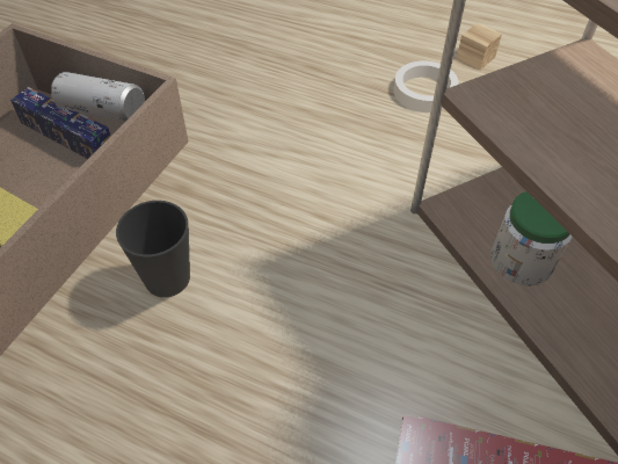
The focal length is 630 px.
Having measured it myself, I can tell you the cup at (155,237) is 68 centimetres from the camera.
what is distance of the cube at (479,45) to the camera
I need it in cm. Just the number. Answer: 90
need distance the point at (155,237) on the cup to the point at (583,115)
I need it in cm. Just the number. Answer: 44.7
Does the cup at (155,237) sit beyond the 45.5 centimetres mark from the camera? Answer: yes
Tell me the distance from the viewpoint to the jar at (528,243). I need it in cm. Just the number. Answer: 62.3
